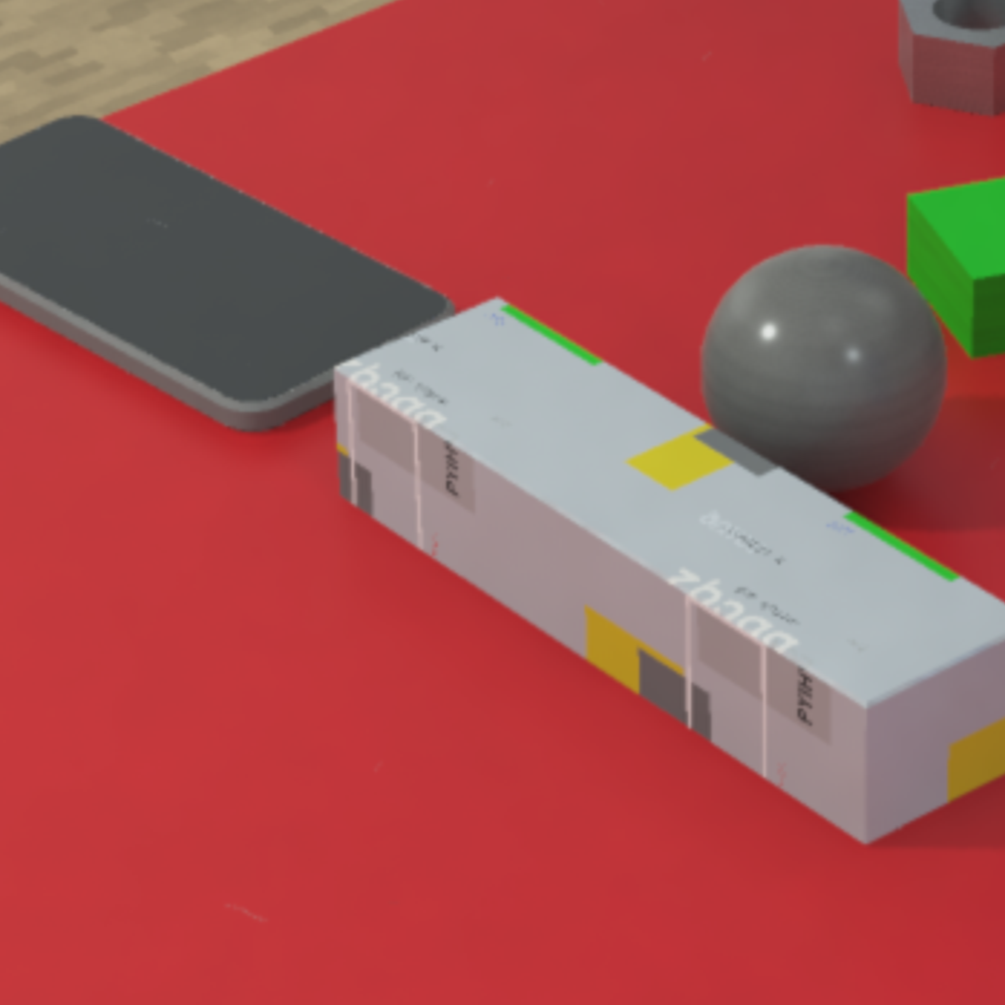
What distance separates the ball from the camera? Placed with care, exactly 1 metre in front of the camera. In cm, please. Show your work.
Distance from the camera = 100.0 cm (from the question)
No estimate is needed, so the answer is 100.0 cm.
